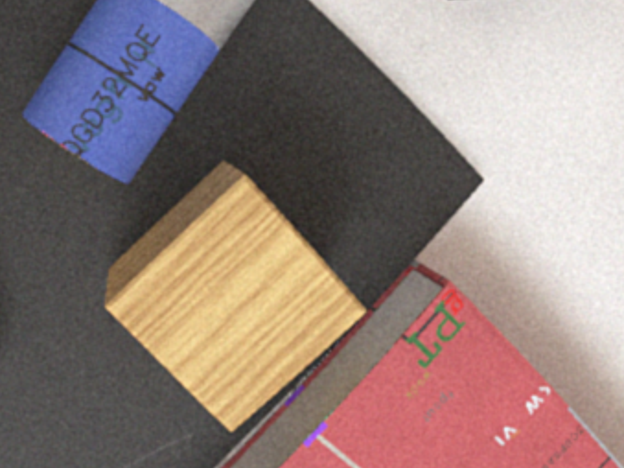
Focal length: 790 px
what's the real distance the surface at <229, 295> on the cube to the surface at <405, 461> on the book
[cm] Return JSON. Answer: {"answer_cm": 7.8}
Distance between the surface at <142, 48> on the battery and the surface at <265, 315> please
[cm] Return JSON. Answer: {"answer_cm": 6.9}
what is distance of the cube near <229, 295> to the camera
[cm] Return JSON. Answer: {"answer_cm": 18}
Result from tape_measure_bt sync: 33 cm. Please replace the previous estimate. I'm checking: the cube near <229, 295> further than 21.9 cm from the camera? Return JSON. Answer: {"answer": true}
